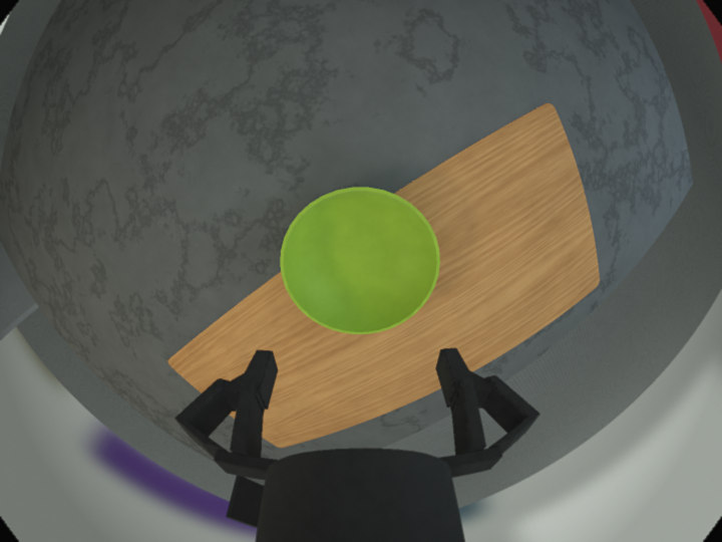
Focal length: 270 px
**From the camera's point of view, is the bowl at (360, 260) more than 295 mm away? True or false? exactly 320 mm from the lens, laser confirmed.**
True

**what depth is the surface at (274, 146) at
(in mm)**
It's 267 mm away.

